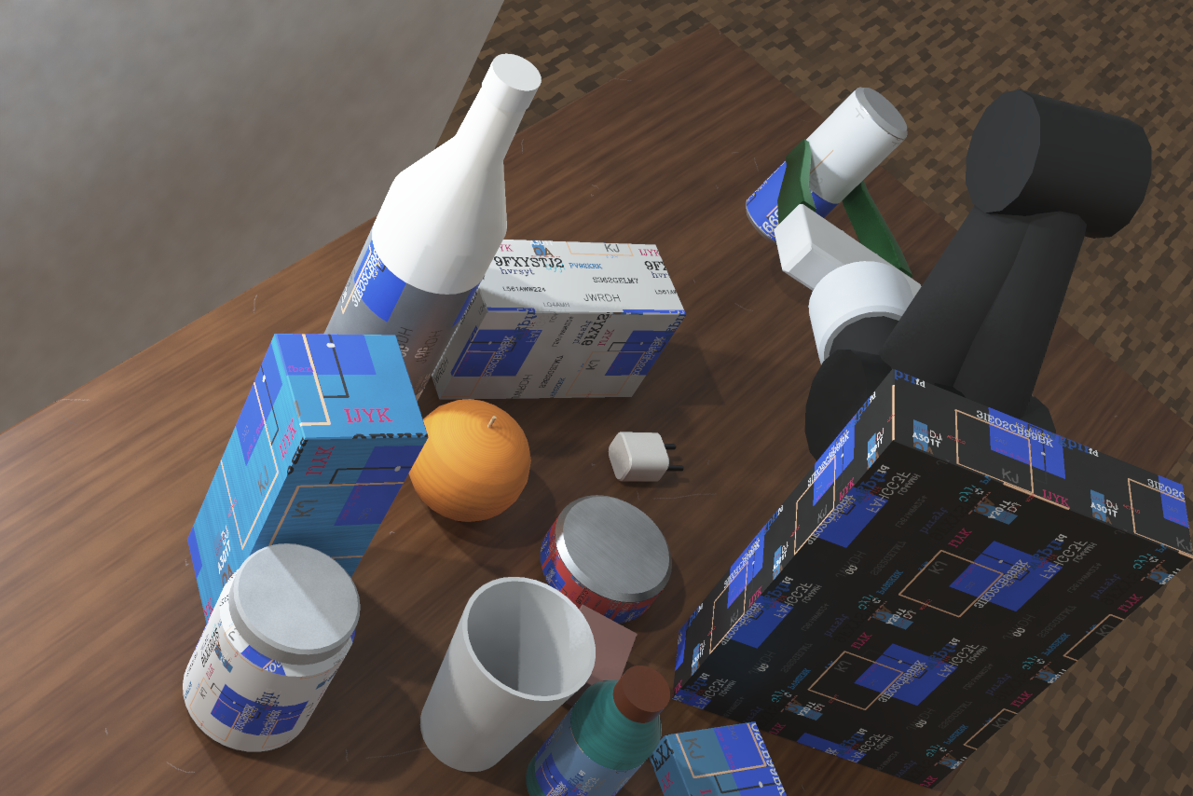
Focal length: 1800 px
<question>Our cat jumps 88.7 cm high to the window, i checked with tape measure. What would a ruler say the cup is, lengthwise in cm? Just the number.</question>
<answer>12.3</answer>
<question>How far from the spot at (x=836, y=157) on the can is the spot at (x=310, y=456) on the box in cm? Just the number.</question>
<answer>57.5</answer>
